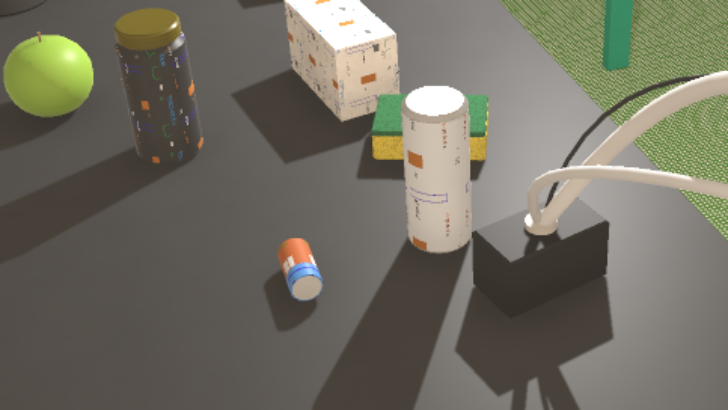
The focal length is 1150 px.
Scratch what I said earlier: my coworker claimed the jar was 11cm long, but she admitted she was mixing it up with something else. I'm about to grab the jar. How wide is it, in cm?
5.9cm

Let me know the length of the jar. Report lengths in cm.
14.3cm

